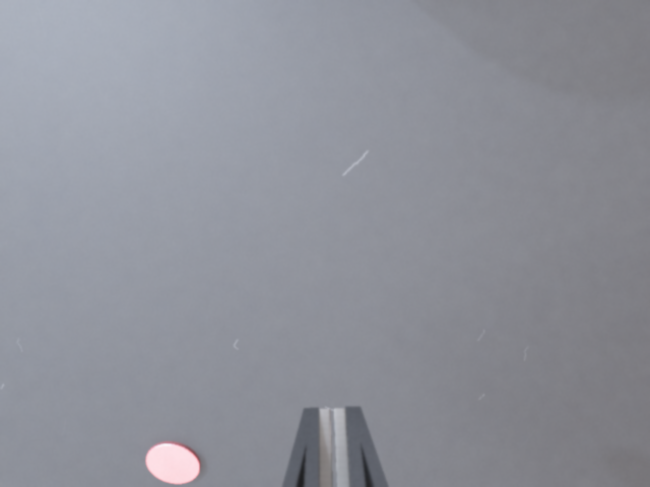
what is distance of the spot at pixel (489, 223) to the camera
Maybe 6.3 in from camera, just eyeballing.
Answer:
5.9 in
